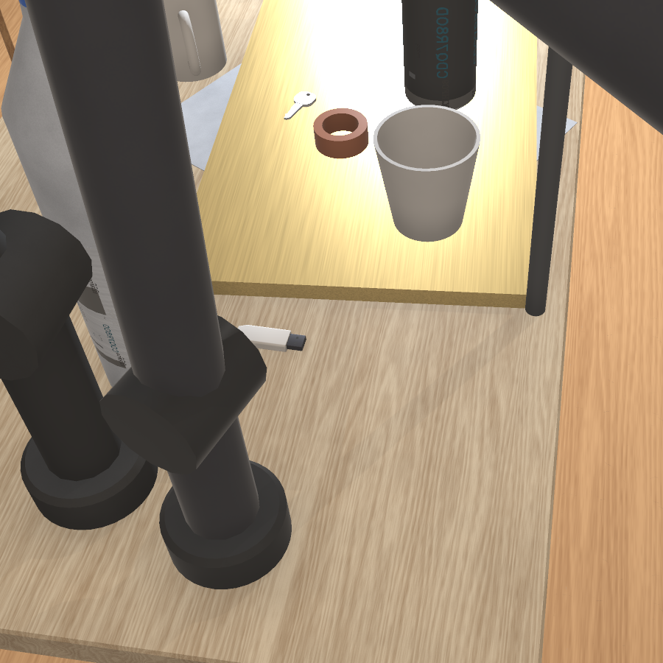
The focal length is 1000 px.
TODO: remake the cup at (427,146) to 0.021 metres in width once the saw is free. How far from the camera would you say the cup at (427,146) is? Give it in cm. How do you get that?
True size ≈ 7.2 cm
Opposite edges: (383, 183), (475, 160)
Size in the image = sqrt((475 - 383)^2 + (183 - 160)^2) = 95 px
Distance = focal length * true size / size in the image = 1000 * 7.2 / 95 = 75.8 cm
